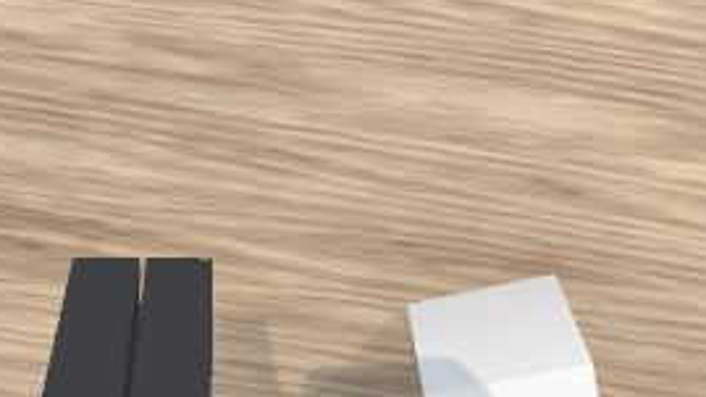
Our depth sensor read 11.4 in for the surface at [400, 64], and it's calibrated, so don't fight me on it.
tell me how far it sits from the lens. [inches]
11.4 in
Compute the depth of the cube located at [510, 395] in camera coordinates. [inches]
11.4 in
